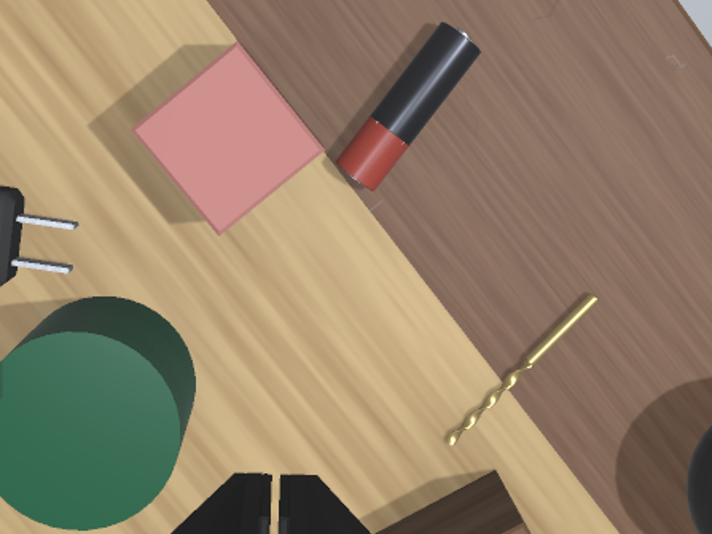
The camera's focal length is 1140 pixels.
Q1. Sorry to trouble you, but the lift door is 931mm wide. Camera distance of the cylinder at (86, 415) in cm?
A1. 29.2cm

